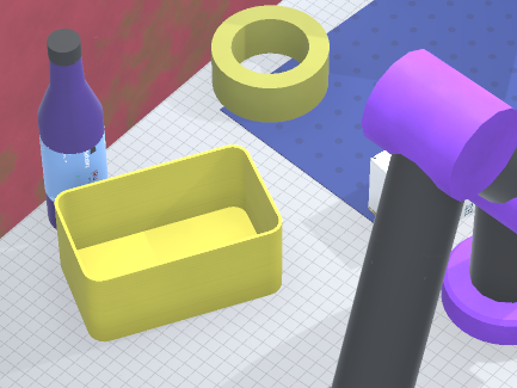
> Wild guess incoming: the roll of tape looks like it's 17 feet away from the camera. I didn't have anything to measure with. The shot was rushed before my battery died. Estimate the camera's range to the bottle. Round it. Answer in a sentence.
The distance from the camera to the bottle is 7 feet.
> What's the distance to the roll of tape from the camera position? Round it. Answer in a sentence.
In camera coordinates, the roll of tape has a depth of 8 feet.
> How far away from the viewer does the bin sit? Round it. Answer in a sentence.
The distance from the camera to the bin is 7 feet.
